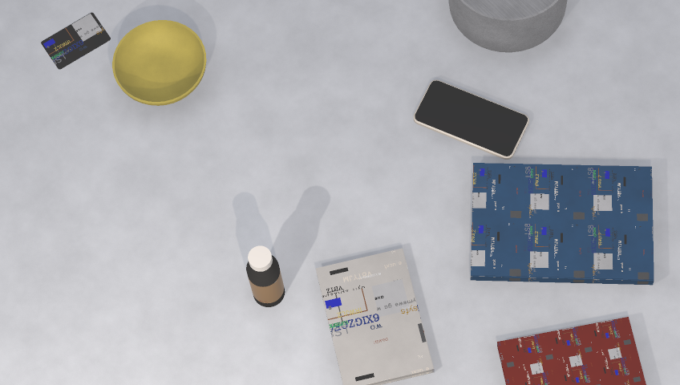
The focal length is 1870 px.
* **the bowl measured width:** 0.13 m
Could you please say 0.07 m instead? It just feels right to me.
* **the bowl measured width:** 0.13 m
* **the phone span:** 0.15 m
